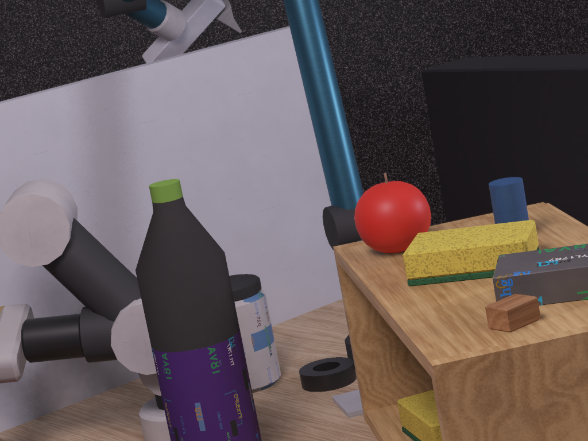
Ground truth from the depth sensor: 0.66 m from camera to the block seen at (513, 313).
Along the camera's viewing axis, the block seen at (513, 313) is 0.66 m out.
